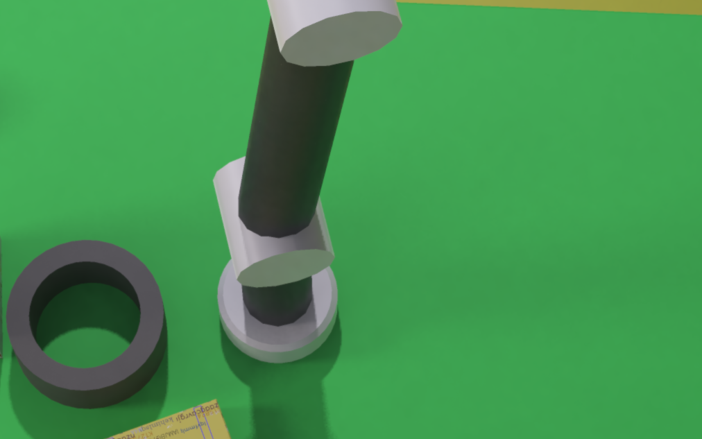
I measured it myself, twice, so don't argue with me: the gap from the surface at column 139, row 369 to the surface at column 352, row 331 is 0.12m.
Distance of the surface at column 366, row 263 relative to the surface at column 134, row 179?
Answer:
0.13m
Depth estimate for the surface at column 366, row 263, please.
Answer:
1.41m
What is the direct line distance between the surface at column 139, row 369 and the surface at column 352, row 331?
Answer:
0.12m
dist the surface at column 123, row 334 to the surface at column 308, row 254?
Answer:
0.19m
